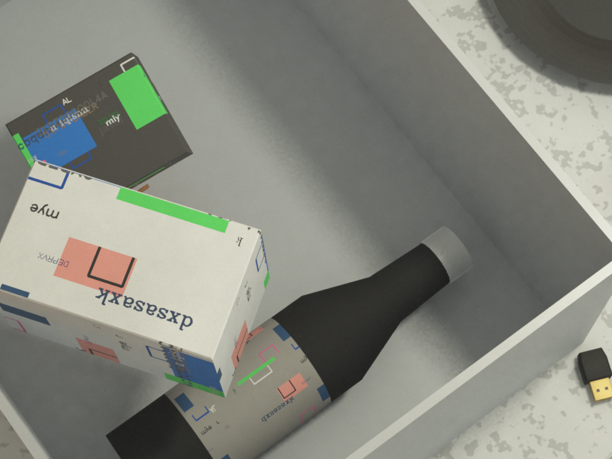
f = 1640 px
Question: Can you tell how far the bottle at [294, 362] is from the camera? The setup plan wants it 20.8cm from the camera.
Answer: approximately 91.7cm

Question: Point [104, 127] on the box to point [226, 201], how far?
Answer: approximately 13.6cm

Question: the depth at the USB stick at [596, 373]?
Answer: approximately 96.9cm

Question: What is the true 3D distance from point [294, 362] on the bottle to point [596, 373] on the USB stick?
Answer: approximately 18.6cm

